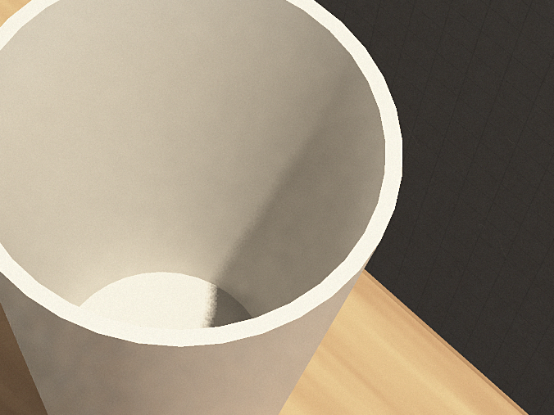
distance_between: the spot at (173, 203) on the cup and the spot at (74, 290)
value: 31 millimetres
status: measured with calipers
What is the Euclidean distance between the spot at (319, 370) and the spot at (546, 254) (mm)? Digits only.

293

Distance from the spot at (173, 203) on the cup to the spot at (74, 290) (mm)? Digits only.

31

